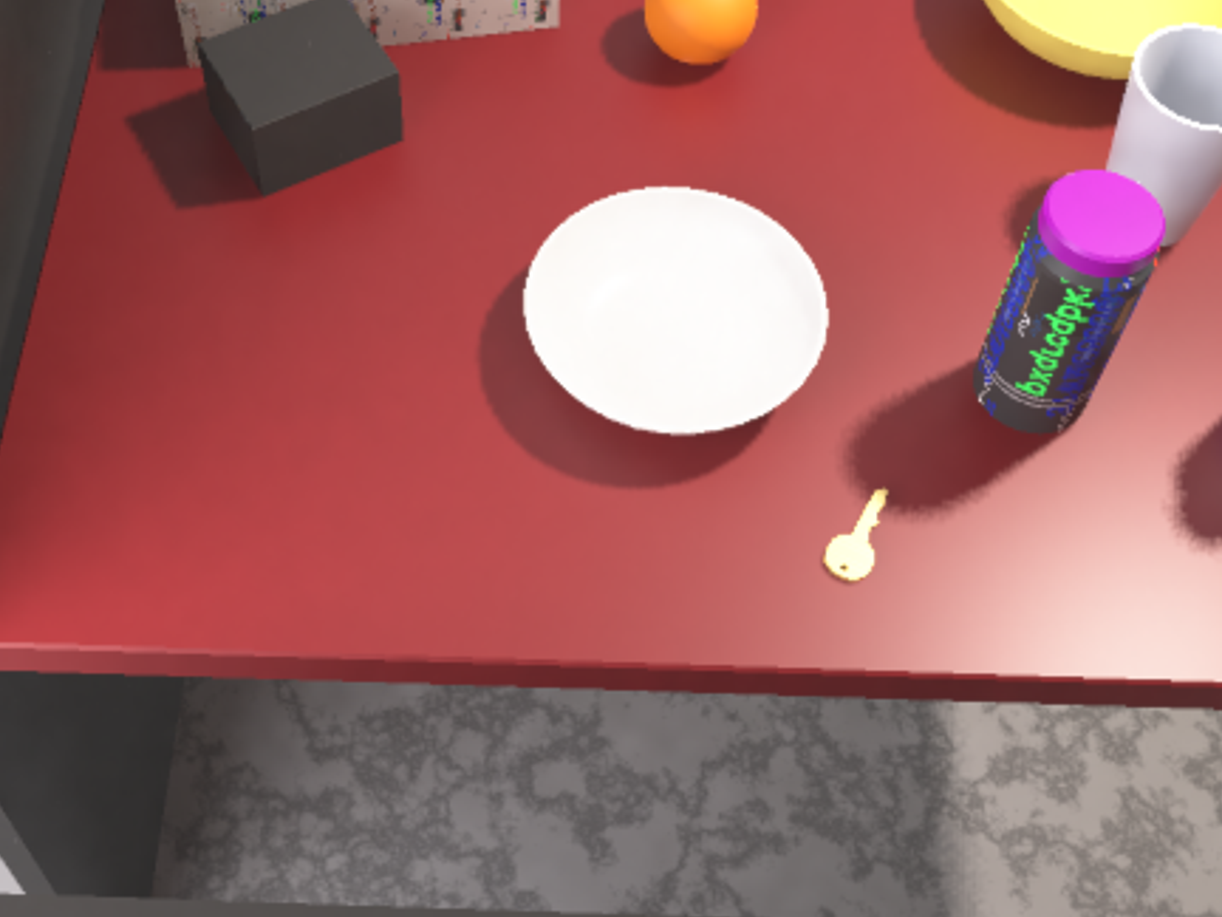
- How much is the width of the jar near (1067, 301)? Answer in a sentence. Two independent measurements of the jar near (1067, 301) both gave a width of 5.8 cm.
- Width-wise, the jar near (1067, 301) comes in at 5.8 cm.
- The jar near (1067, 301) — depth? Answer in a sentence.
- The camera sees the jar near (1067, 301) at a depth of 83.4 cm.
